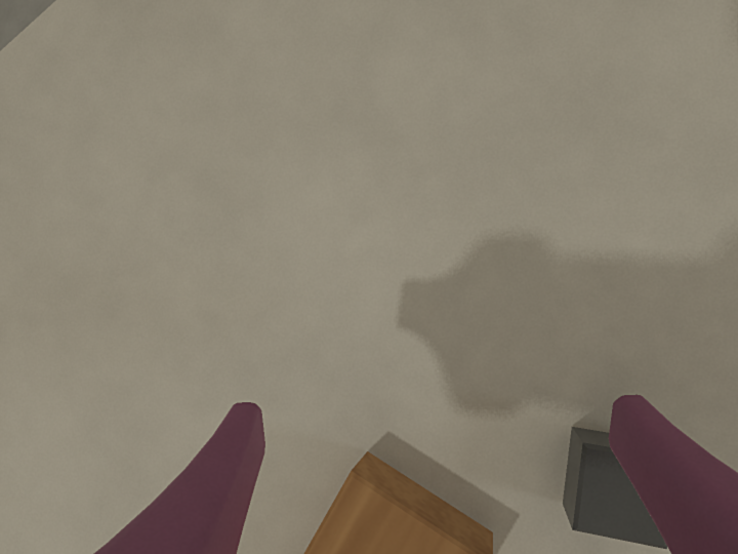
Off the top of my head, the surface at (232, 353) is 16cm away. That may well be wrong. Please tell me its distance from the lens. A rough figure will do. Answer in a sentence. The camera is separated from the surface at (232, 353) by 21cm.
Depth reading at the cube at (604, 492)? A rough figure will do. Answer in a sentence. The cube at (604, 492) has a depth from the camera of 16cm.
